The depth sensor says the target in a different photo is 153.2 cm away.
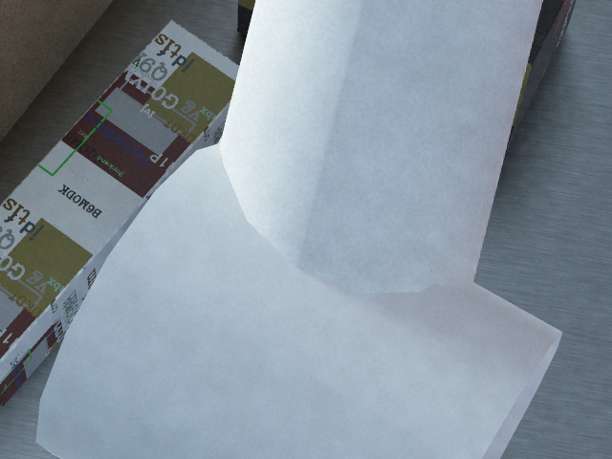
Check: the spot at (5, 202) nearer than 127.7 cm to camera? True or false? true
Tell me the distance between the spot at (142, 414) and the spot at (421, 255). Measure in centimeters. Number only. 6.5
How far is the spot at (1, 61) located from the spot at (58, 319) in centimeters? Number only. 10.6
